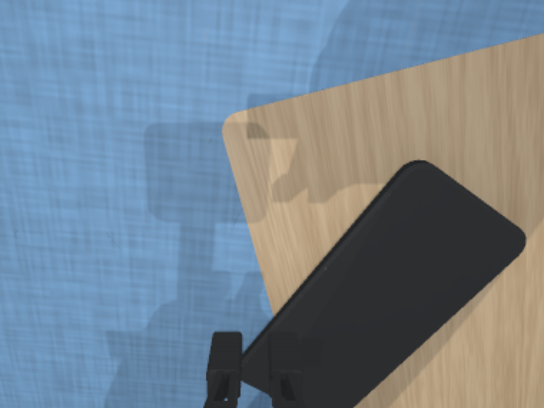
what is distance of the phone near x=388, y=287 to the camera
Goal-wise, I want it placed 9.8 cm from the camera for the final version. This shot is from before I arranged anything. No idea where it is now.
19.6 cm
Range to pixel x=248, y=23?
15.8 cm
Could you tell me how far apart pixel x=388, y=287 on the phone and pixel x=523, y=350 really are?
10 cm
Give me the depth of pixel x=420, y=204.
18 cm
